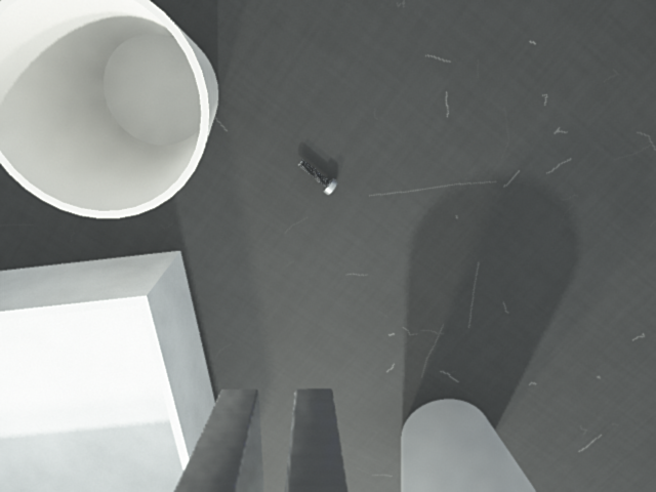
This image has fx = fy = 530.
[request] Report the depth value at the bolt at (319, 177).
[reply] 29.6 centimeters
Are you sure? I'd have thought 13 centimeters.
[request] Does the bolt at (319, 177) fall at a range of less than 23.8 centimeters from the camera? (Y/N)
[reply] N
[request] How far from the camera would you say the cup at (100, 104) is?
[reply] 27.9 centimeters
